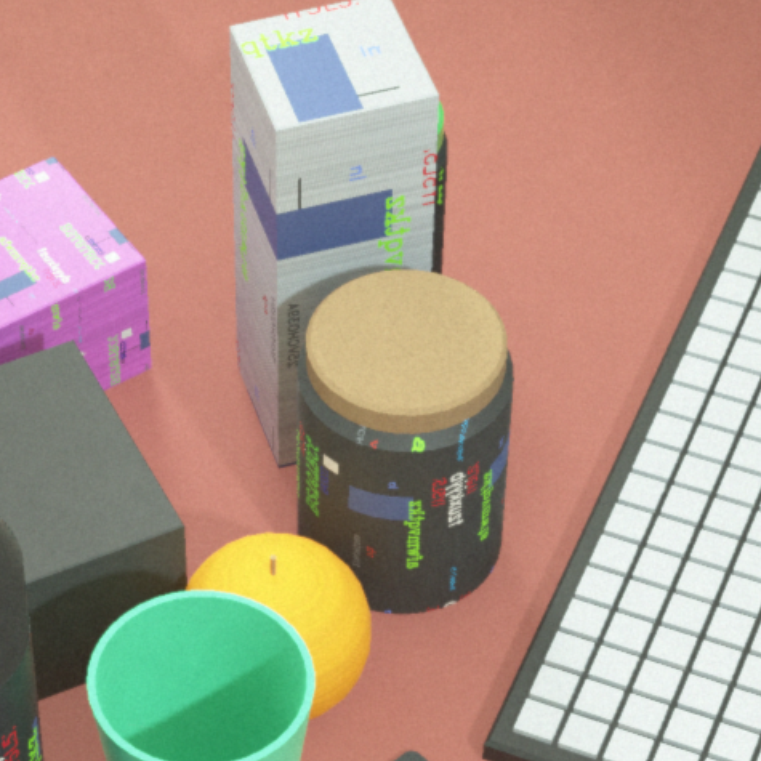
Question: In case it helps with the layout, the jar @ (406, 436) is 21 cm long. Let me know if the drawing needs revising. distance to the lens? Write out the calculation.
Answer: Real size ≈ 21.0 cm (from the question)
Edge pixels: (405, 269), (405, 614)
Apparent size = 614 − 269 = 345 px
Focal length ≈ 3120 px
Depth = focal length × real size / apparent size = 3120 × 21.0 / 345 = 189.9 cm
